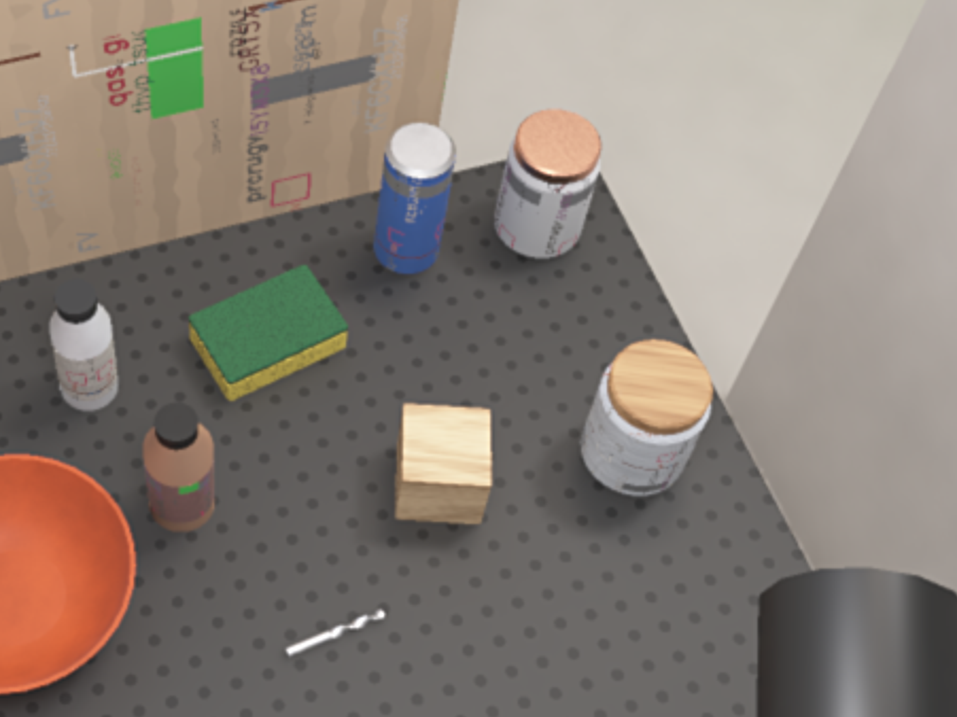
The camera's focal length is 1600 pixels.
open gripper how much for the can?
5 cm
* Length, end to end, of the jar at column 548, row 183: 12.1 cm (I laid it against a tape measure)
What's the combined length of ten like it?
121 cm
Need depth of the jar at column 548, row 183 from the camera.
122.5 cm
